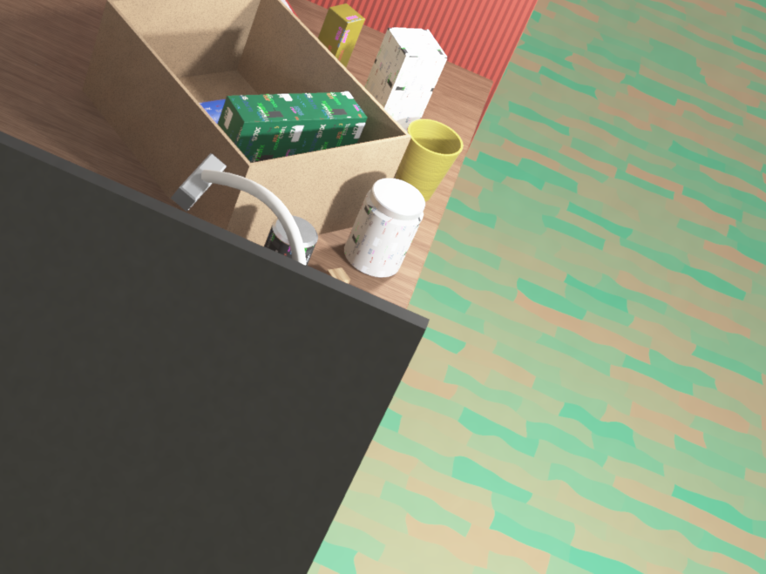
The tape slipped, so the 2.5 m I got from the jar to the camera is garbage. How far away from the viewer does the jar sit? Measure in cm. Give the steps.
Real size ≈ 14.6 cm
Edge pixels: (364, 272), (405, 182)
Size in pixels = √((405 − 364)² + (272 − 182)²) = 99 px
Focal length ≈ 1600 px
Distance from the camera = focal length × real size / size in pixels = 1600 × 14.6 / 99 = 236.0 cm
